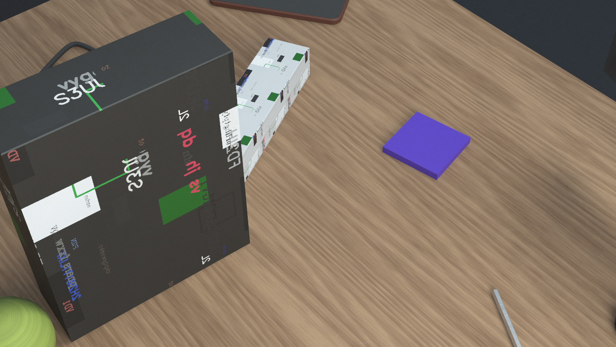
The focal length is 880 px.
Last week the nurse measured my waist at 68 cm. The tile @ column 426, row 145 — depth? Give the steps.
Real span ~ 6.2 cm
Edge pixels: (398, 130), (454, 159)
Span in pixels = sqrt((454 - 398)**2 + (159 - 130)**2) = 63 px
Depth = focal length * real span / span in pixels = 880 * 6.2 / 63 = 86.6 cm
